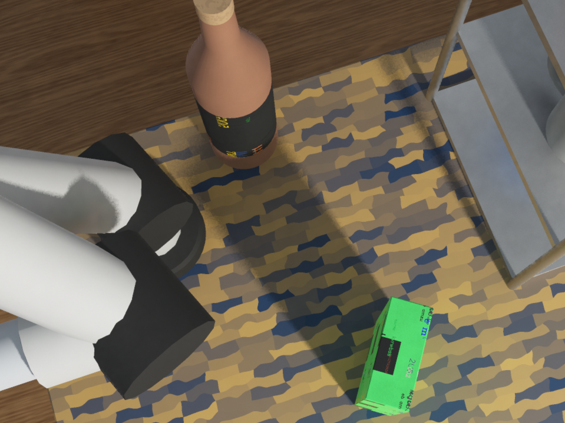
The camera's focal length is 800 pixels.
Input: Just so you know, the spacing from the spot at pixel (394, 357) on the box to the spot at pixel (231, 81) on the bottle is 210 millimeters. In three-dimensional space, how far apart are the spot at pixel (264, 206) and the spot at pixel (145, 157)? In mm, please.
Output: In the real scene, the spot at pixel (264, 206) and the spot at pixel (145, 157) are separated by 148mm, point to point.
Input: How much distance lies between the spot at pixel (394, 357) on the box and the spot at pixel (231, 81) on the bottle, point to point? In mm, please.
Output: From the spot at pixel (394, 357) on the box to the spot at pixel (231, 81) on the bottle it is 210mm.
